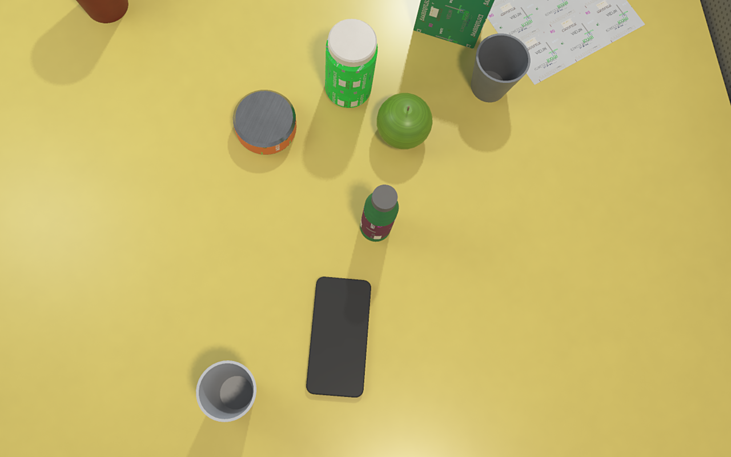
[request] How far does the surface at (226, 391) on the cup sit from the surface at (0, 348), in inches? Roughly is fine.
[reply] 11 inches
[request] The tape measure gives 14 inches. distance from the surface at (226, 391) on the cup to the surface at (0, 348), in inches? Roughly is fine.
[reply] 14 inches
